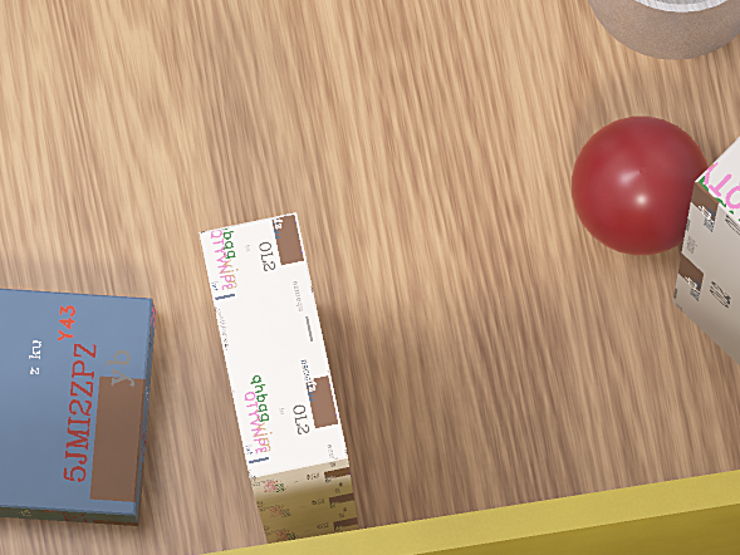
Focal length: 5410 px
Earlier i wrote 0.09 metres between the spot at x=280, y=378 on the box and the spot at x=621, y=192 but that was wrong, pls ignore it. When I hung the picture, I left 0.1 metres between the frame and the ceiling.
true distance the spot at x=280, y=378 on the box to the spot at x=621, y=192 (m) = 0.2
